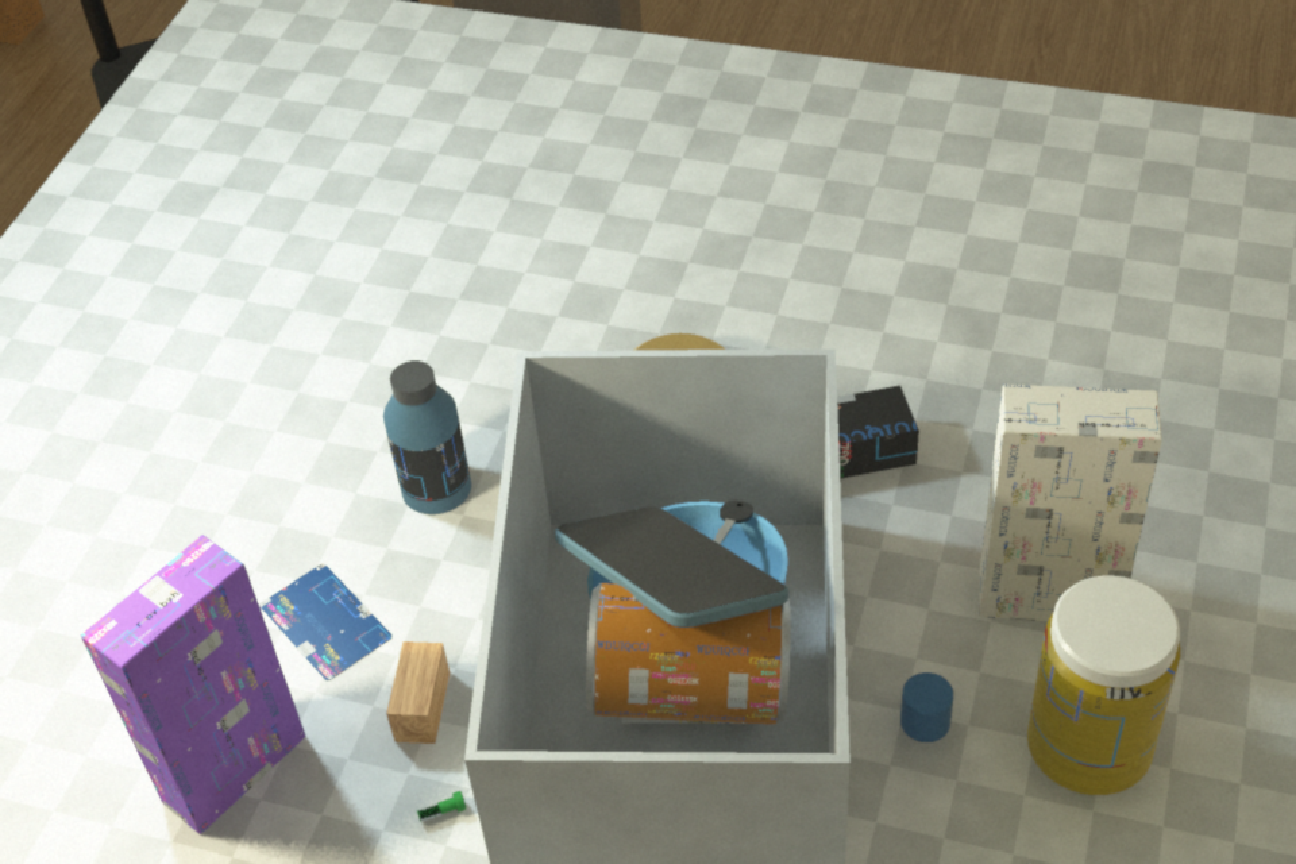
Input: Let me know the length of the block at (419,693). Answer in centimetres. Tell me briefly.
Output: Roughly 6.3 cm.
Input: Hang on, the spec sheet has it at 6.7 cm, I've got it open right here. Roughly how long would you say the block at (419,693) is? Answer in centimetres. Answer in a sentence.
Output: The answer is 6.7 cm.
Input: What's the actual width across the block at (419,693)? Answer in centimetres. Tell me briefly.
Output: 3.6 cm
